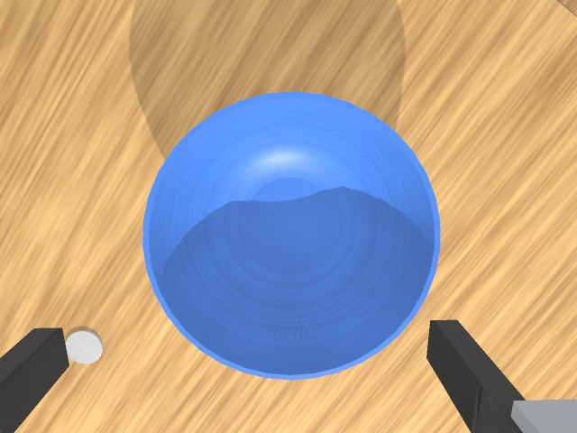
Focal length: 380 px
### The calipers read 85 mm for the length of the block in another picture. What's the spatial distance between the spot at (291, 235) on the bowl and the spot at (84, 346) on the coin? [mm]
162 mm

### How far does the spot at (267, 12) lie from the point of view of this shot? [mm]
220 mm

